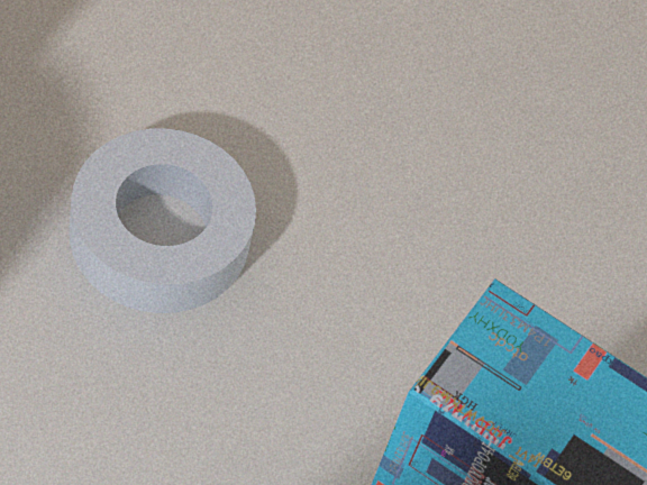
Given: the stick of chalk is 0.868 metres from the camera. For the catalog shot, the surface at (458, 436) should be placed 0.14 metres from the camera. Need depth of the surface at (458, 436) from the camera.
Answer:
0.459 metres, roughly.
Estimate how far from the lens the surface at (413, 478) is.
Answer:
That's 0.486 metres.
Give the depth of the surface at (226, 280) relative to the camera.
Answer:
Its depth is about 0.656 metres.
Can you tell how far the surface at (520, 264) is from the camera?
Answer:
It's 0.686 metres away.
